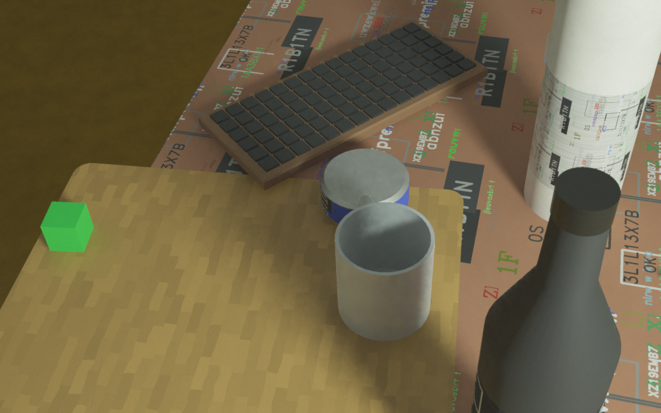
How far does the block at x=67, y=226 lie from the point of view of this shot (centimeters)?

Approx. 76.6 cm.

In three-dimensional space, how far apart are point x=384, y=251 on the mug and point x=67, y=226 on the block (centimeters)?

Approx. 28.9 cm.

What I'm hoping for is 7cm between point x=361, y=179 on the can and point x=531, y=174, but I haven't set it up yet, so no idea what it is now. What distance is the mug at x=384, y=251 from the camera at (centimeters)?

Approx. 73.8 cm.

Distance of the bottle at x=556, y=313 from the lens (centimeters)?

Approx. 43.2 cm.

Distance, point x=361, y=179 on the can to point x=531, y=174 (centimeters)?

Approx. 15.9 cm.

